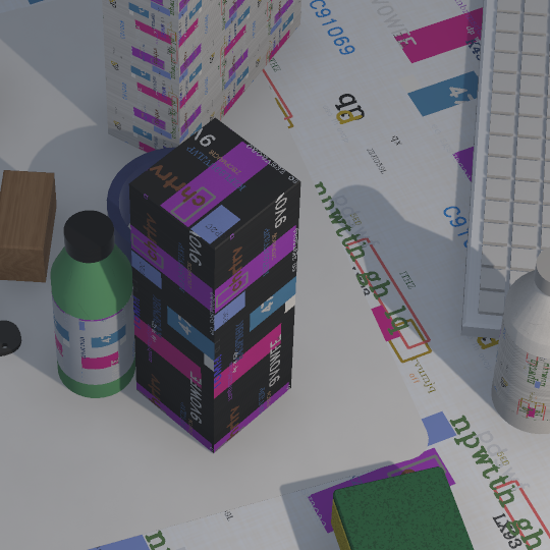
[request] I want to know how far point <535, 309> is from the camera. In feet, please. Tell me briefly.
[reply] It's roughly 5 feet from the lens.
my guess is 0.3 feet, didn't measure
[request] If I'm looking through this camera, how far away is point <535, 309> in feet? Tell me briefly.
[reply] I'd say 5 feet.
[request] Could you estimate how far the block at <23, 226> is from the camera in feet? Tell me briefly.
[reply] About 5.4 feet from the camera.
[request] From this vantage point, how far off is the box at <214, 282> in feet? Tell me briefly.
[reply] It's roughly 4.7 feet from the lens.
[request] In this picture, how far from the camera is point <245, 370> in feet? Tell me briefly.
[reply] That's 5 feet.
